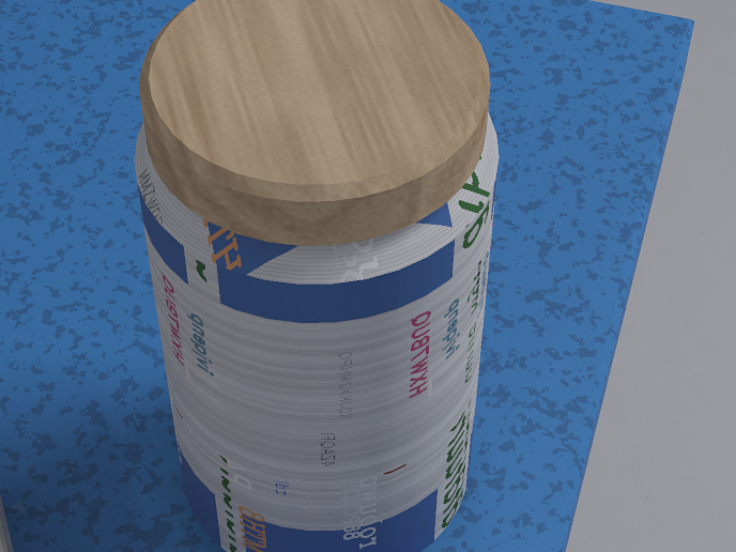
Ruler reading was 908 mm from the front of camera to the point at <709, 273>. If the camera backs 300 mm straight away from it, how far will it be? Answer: 1208 mm
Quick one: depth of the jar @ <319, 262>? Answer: 202 mm
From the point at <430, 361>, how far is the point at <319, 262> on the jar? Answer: 30 mm
